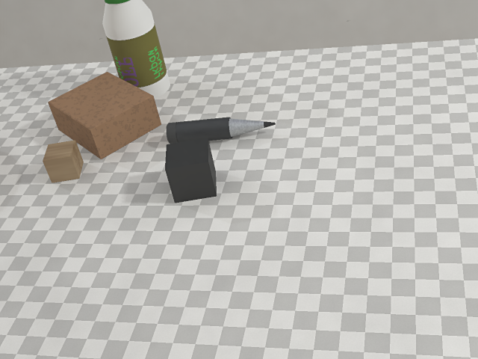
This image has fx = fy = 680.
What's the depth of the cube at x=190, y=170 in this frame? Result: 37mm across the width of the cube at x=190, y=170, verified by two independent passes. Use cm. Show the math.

True span ≈ 3.7 cm (as stated)
Edge pixels: (166, 174), (213, 166)
Apparent span = √((213 - 166)² + (174 - 166)²) = 48 px
Depth = focal length × true span / apparent span = 680 × 3.7 / 48 = 52.4 cm
